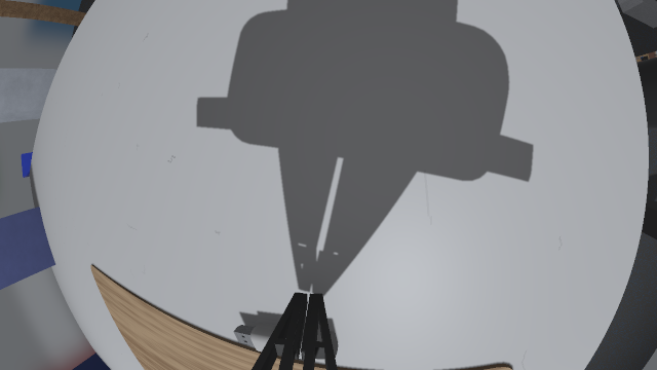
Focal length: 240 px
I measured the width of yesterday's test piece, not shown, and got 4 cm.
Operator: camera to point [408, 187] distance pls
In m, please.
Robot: 0.072
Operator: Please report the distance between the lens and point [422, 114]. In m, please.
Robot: 0.067
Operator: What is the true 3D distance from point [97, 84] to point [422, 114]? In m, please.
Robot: 0.233
